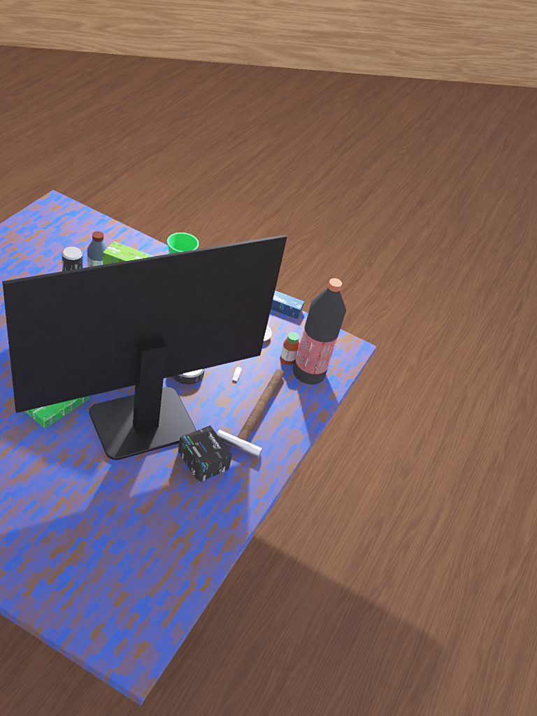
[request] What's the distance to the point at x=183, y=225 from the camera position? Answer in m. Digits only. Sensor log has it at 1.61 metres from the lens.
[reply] 1.61
